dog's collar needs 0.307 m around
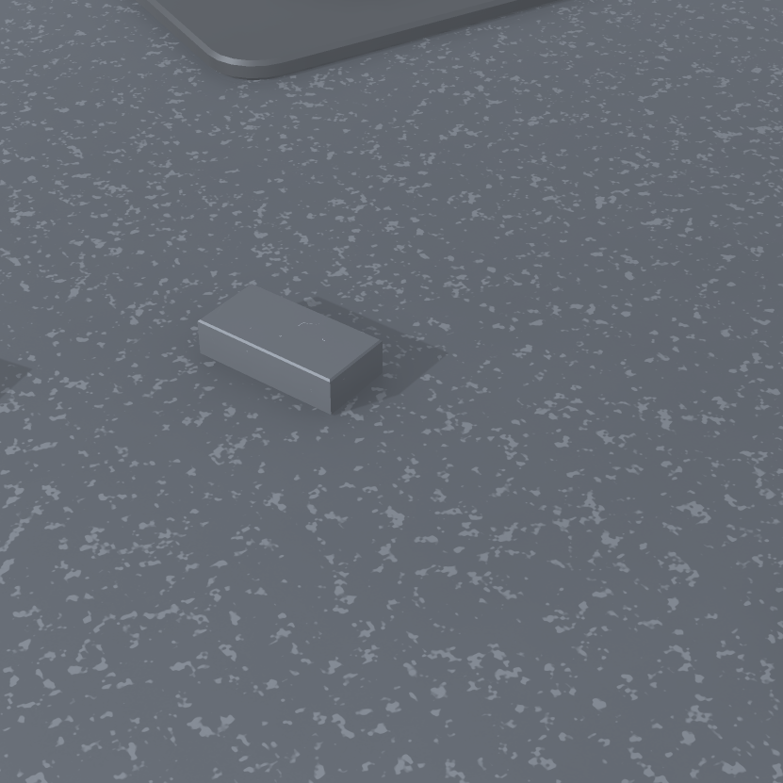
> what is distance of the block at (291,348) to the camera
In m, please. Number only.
0.577
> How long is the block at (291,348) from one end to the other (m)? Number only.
0.063
